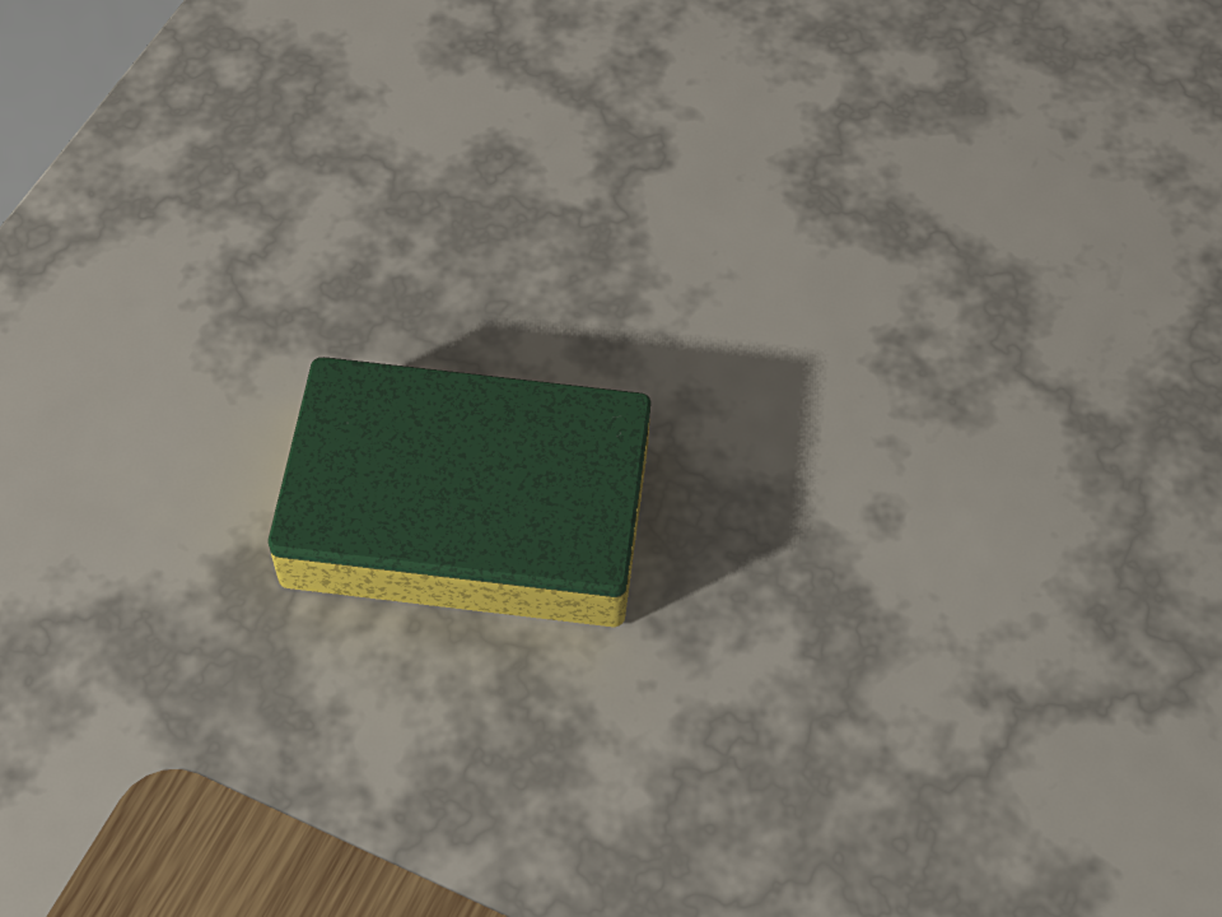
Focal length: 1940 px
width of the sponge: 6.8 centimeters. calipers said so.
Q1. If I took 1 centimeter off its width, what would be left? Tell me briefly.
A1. It works out to 5.8 centimeters.

